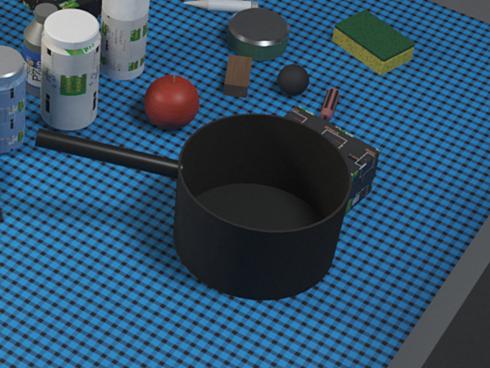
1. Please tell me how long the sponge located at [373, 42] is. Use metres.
It's about 0.1 m long.
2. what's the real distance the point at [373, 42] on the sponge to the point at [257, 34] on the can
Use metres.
I get 0.16 m.
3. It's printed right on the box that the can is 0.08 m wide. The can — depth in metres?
The camera is 1.9 m from the can.
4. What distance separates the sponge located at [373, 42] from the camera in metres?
1.9 m.
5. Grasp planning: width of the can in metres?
0.08 m
